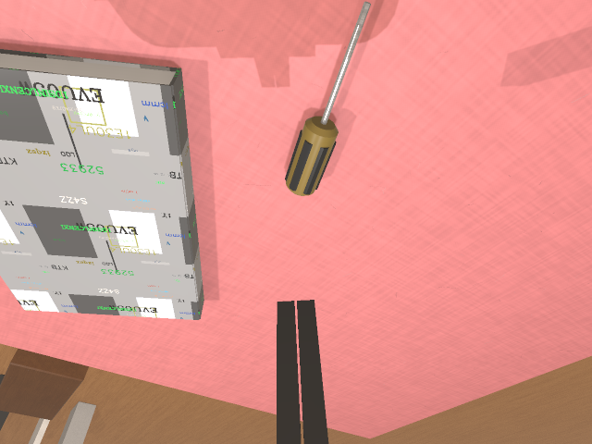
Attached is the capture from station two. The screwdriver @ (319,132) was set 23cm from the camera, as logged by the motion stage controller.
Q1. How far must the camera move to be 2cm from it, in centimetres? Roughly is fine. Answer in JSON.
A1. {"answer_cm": 21}

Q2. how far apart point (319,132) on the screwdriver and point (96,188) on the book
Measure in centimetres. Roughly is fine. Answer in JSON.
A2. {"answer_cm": 15}

